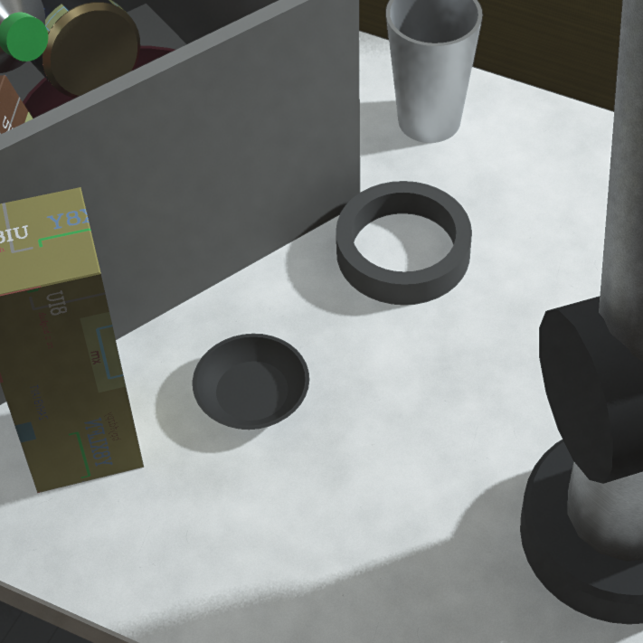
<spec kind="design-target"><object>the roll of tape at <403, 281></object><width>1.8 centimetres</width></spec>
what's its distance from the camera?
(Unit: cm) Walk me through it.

Actual size ≈ 9.7 cm
Edge pixels: (336, 243), (470, 243)
Size in the image = 470 - 336 = 134 px
Focal length ≈ 1500 px
Depth = focal length · actual size / size in the image = 1500 · 9.7 / 134 = 108.6 cm
